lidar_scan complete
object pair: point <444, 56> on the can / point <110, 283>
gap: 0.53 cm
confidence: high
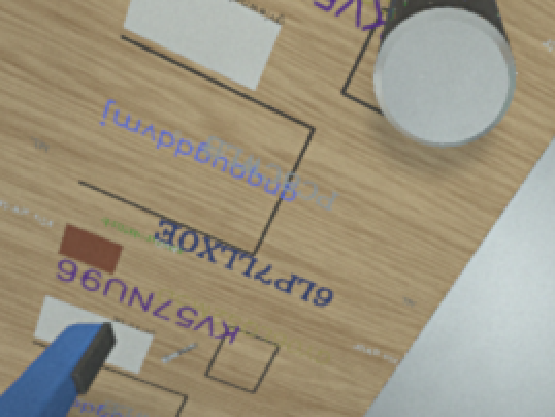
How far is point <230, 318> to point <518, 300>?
96.8 cm.
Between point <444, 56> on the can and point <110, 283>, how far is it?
About 35.3 cm, going by the photo. Is 0.53 cm a typo?
